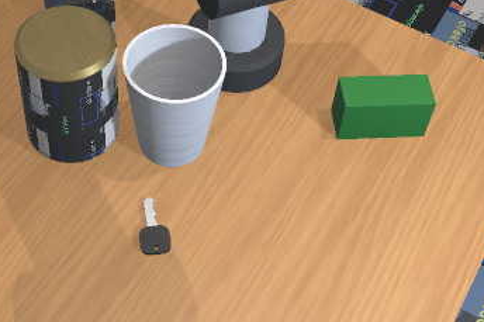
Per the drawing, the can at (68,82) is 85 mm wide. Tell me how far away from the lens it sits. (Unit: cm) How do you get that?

Physical span ≈ 8.5 cm (your figure)
Opposite edges: (20, 86), (117, 82)
Span in the image = √((117 − 20)² + (86 − 82)²) = 97 px
Focal length ≈ 950 px
Depth = focal length × physical span ÷ span in the image = 950 × 8.5 ÷ 97 = 83.2 cm
